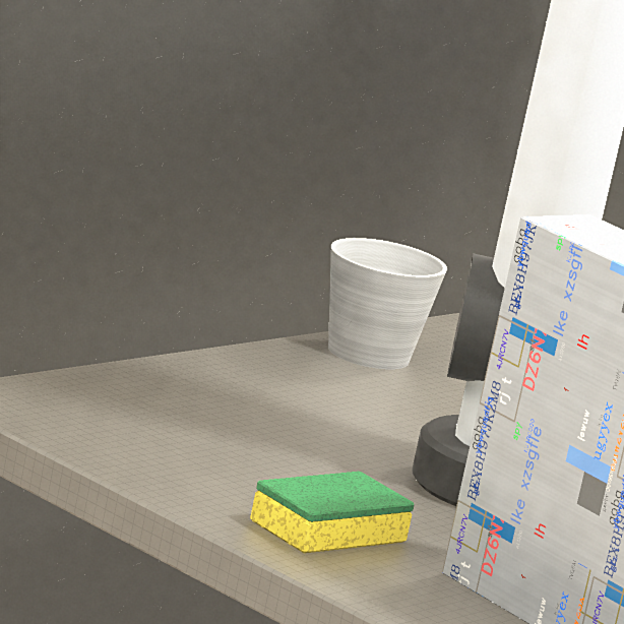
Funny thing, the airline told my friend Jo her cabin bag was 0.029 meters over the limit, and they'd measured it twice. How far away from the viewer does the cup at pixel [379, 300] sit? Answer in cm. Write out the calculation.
True size ≈ 7.2 cm
Edges: (331, 294), (428, 314)
Size in pixels = √((428 − 331)² + (314 − 294)²) = 99 px
Focal length ≈ 3450 px
Depth = focal length × true size ÷ size in pixels = 3450 × 7.2 ÷ 99 = 250.9 cm
